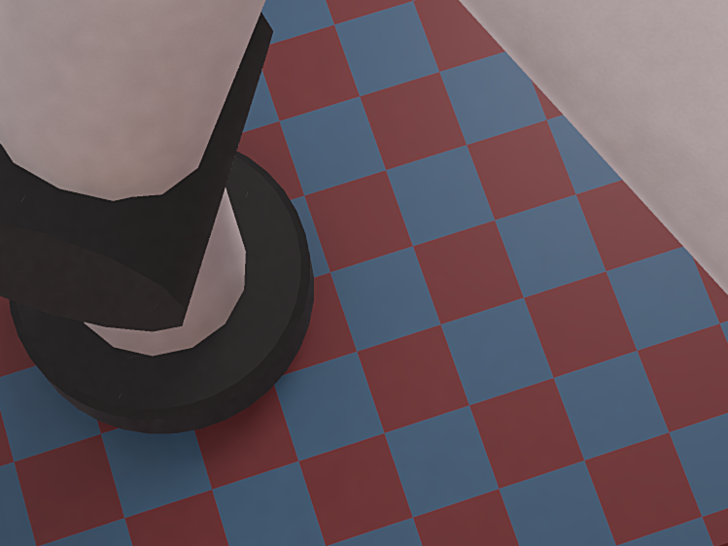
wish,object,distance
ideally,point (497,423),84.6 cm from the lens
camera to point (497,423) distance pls 79.7 cm
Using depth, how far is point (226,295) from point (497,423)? 14.2 cm
